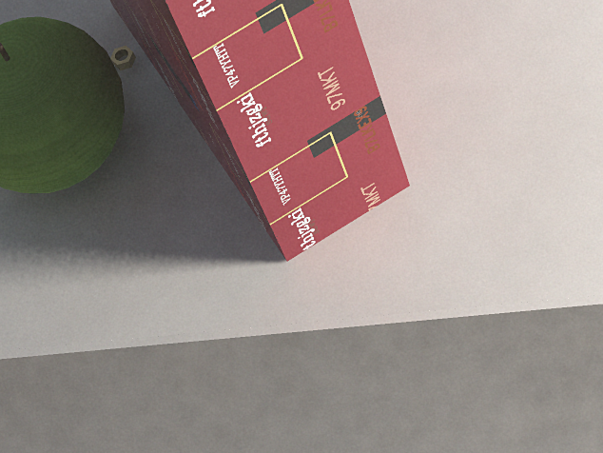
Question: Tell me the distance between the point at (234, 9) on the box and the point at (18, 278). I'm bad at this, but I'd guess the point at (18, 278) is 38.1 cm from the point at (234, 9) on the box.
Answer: 21.4 cm

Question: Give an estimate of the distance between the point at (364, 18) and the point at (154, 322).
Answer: 17.2 cm

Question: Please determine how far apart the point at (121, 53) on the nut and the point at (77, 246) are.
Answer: 10.1 cm

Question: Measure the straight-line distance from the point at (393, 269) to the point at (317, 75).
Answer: 10.7 cm

